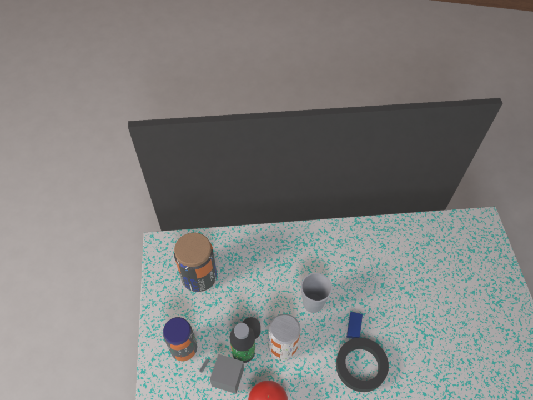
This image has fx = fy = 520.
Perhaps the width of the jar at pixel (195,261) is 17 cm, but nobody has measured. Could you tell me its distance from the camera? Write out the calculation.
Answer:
Real span ≈ 8.3 cm
Edge pixels: (177, 266), (214, 258)
Span in pixels = sqrt((214 - 177)^2 + (266 - 258)^2) = 38 px
Distance = focal length * real span / span in pixels = 520 * 8.3 / 38 = 113.6 cm
